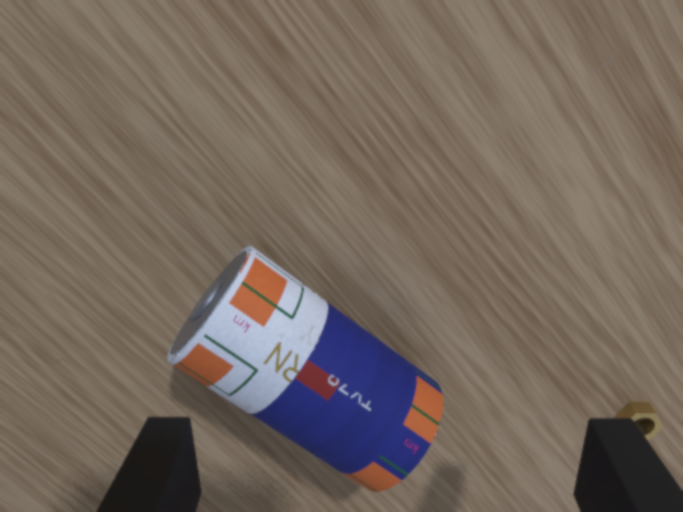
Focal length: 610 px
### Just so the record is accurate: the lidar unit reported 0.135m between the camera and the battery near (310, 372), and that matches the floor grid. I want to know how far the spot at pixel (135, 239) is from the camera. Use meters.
0.156m

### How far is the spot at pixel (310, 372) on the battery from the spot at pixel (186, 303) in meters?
0.047m

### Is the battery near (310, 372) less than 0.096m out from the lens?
nope

